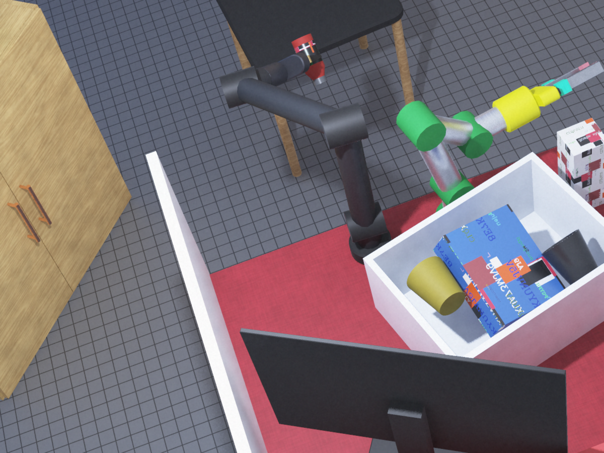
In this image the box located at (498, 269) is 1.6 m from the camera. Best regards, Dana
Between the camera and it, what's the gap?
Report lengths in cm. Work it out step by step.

Depth ~ 160.0 cm (given)
There's nothing to calculate: the depth is 160.0 cm.
